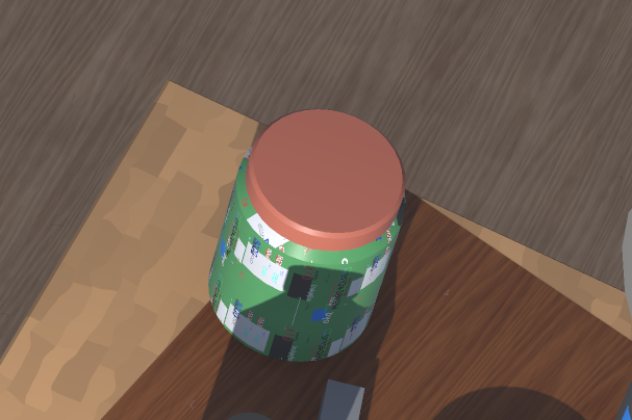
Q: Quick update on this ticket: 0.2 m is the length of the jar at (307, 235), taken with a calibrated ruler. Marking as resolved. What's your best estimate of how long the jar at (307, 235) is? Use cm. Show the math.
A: Real span ≈ 20.0 cm (given)
Answer: 20.0 cm
